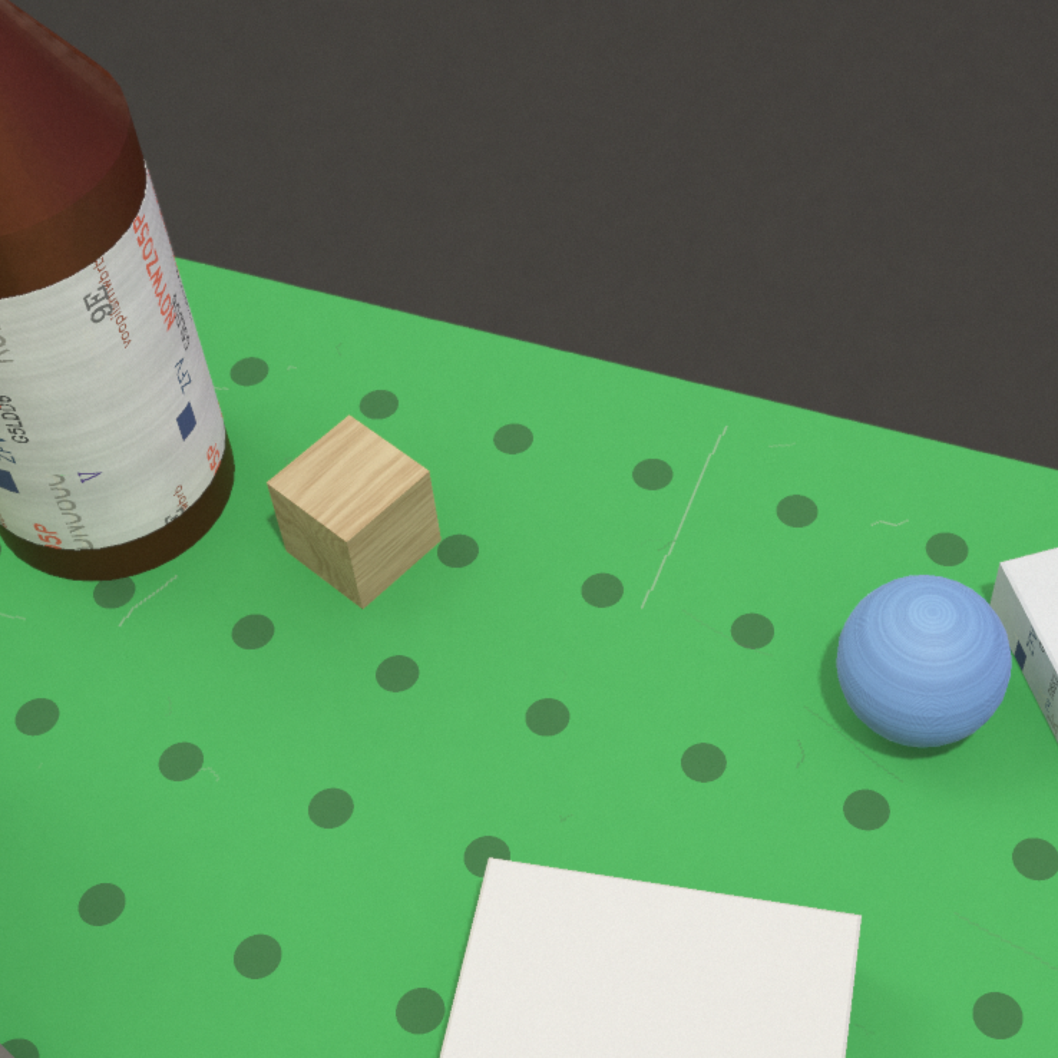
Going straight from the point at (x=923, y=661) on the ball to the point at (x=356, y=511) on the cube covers 15 cm.
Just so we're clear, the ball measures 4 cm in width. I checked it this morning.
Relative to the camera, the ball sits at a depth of 43 cm.
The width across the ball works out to 4 cm.
